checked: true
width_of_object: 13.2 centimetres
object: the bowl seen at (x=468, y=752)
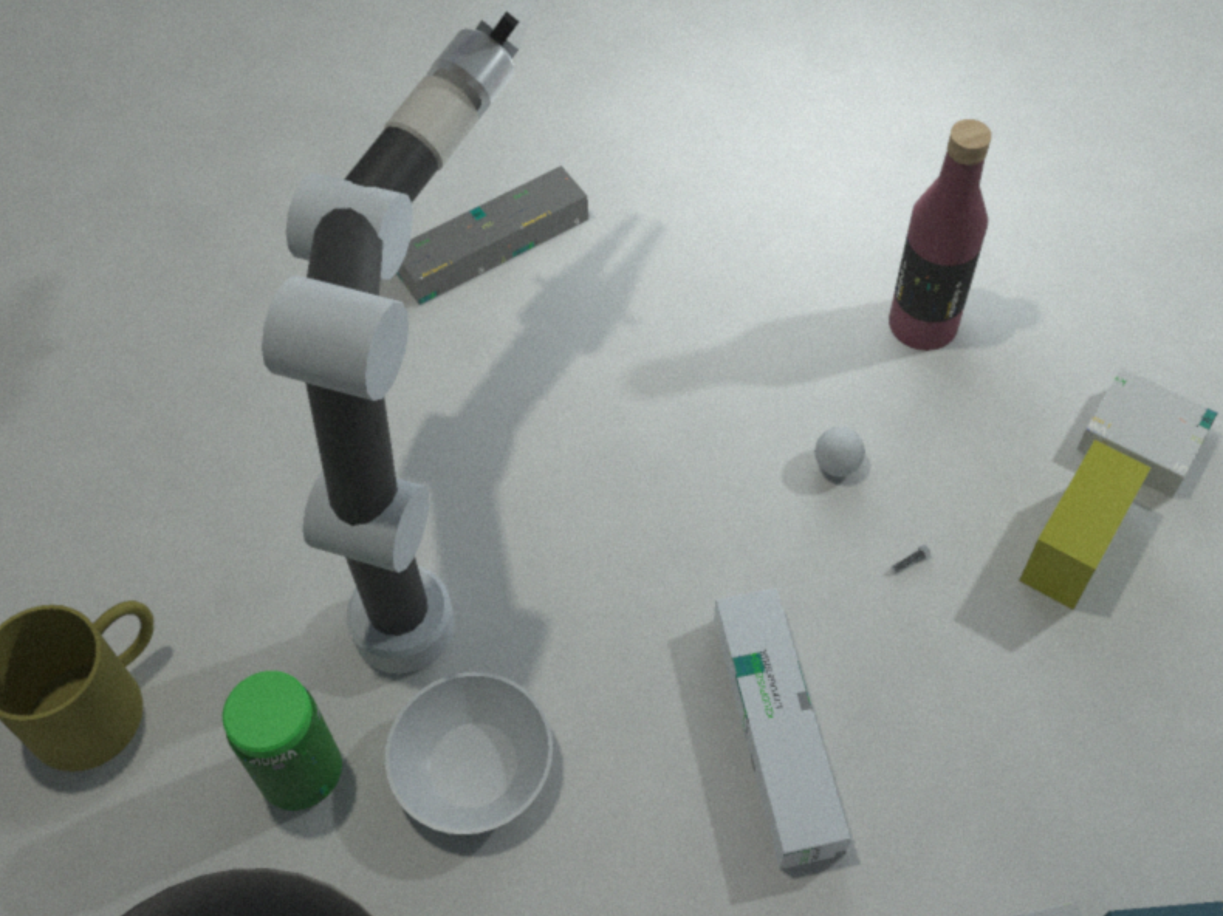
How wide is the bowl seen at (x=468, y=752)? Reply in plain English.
13.2 centimetres
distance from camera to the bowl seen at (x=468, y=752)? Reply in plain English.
118.8 centimetres.
